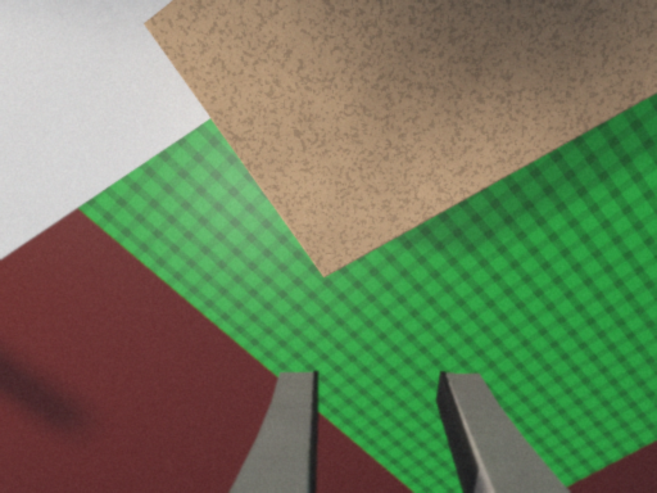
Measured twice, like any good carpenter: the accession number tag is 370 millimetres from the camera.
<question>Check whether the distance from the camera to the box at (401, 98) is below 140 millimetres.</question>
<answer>No.</answer>
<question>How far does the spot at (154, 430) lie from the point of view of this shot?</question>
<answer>Around 1337 millimetres.</answer>
